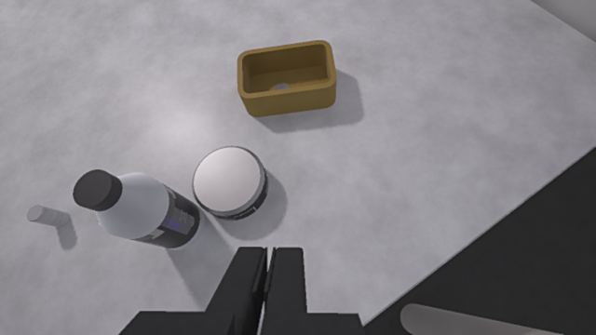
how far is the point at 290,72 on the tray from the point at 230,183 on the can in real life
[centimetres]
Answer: About 19.1 centimeters.
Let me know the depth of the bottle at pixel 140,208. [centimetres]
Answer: About 24.3 centimeters.
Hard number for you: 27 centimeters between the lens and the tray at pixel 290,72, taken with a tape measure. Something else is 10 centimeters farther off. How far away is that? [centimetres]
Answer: 37 centimeters.
